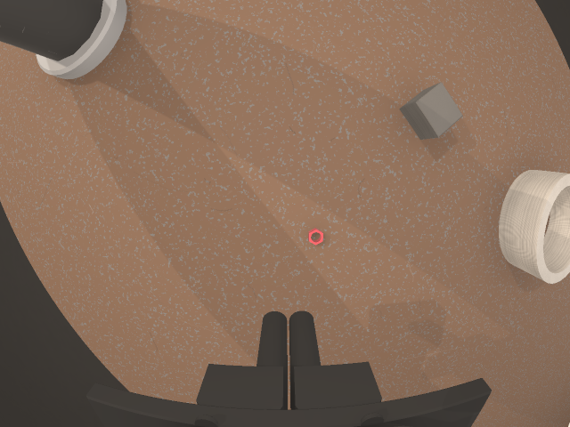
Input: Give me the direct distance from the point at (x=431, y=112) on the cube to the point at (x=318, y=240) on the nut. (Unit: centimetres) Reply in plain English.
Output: 11.4 centimeters
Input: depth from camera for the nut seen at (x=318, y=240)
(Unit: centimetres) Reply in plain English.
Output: The nut seen at (x=318, y=240) sits about 19 centimeters away.
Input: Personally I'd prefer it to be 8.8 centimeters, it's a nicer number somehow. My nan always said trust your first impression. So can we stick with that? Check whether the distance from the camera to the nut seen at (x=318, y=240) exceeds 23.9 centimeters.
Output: Nope
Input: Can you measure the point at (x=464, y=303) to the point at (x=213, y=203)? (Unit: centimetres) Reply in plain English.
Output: Estimated: 23 centimeters.
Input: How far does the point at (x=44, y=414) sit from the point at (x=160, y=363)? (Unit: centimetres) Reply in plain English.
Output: It comes to 238.6 centimeters.
